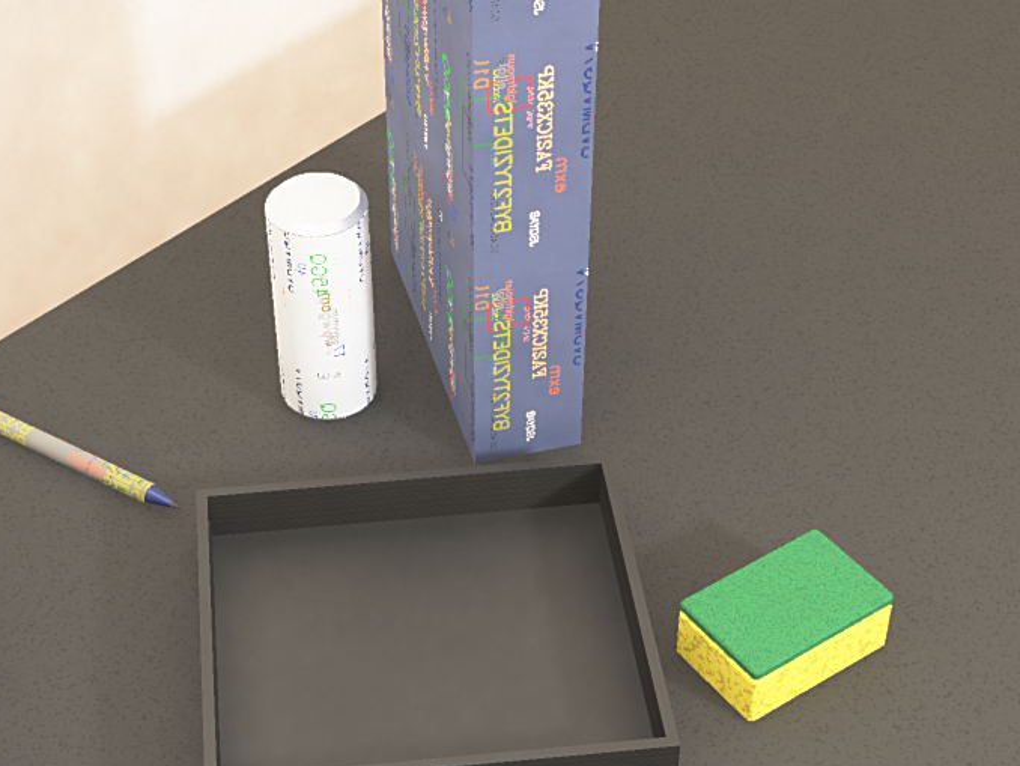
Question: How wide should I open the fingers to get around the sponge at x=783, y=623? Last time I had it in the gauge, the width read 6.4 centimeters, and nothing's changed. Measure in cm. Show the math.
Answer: Physical size ≈ 6.4 cm (from the question)
No estimate is needed, so the answer is 6.4 cm.
